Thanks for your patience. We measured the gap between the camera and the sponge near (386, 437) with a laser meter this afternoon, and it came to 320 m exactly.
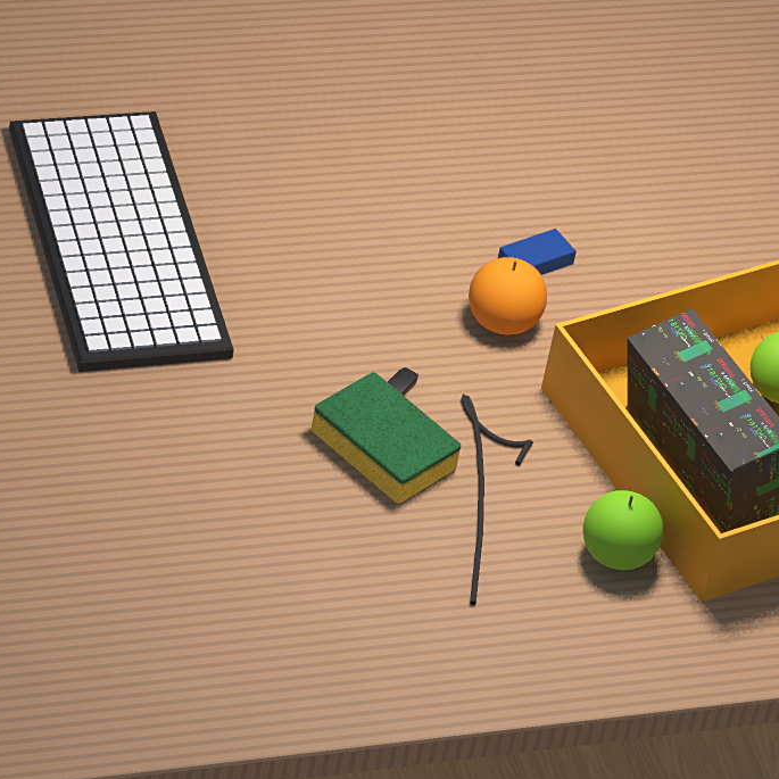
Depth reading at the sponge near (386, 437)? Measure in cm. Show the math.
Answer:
320 m can't be right, so I'll go by the picture.
Actual size ≈ 11.2 cm
Edge pixels: (335, 394), (436, 480)
Size in pixels = sqrt((436 - 335)^2 + (480 - 394)^2) = 133 px
Focal length ≈ 3960 px
Depth = focal length * actual size / size in pixels = 3960 * 11.2 / 133 = 333.5 cm
